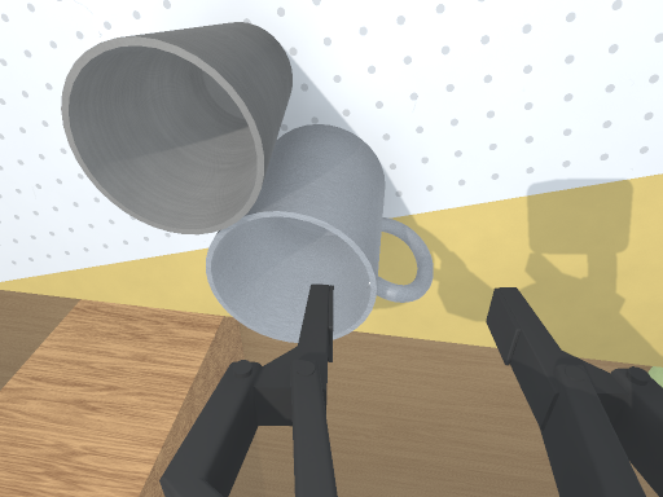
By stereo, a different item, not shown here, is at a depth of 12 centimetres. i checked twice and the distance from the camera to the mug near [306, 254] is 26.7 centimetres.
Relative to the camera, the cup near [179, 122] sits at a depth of 21.2 centimetres.
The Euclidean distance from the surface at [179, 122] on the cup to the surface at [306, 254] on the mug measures 10.6 centimetres.
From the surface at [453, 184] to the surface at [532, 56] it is 7.7 centimetres.
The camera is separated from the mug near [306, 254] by 26.7 centimetres.
